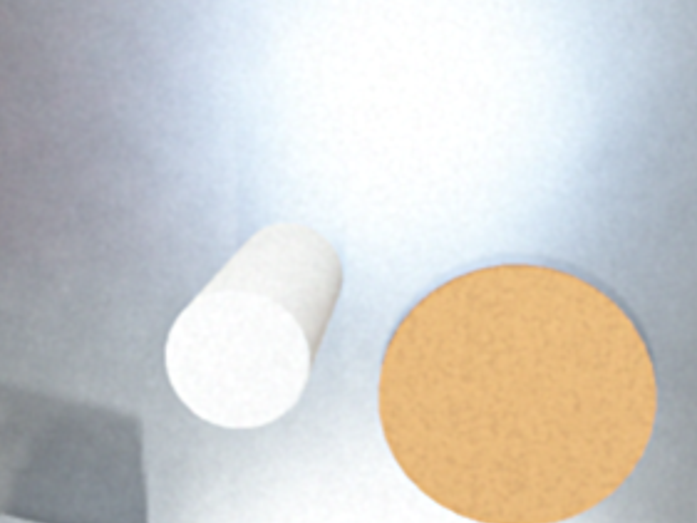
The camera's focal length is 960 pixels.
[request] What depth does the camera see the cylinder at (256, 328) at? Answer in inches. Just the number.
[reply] 9.4
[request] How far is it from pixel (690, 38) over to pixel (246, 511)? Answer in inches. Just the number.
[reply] 8.6
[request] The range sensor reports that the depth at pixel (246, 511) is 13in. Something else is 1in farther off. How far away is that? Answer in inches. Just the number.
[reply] 14
